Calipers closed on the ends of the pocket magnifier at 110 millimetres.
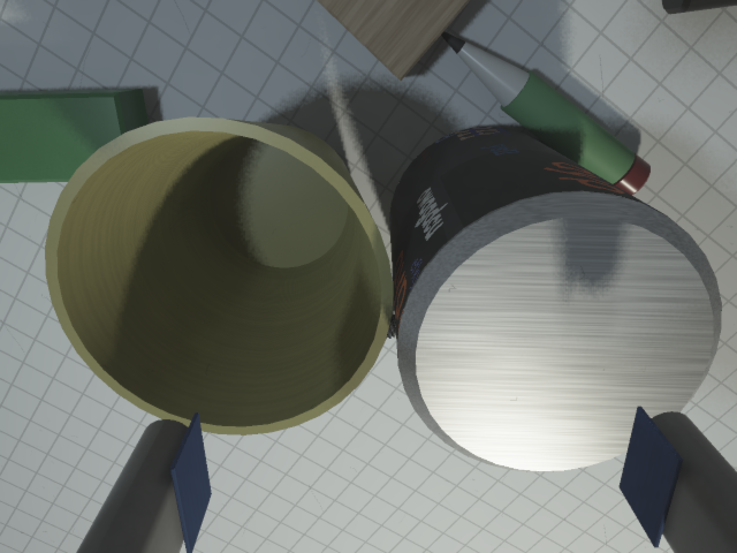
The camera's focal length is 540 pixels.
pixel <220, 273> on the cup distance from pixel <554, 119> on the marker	136 millimetres
